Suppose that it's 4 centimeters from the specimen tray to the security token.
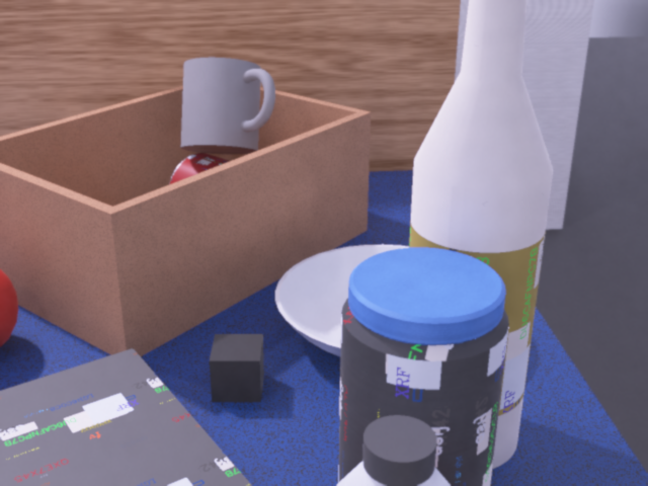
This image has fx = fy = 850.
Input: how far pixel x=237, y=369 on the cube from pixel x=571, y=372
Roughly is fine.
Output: 24 centimeters.
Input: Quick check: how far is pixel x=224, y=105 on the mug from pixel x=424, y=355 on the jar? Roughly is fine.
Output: 42 centimeters.
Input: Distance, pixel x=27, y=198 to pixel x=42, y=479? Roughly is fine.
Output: 24 centimeters.
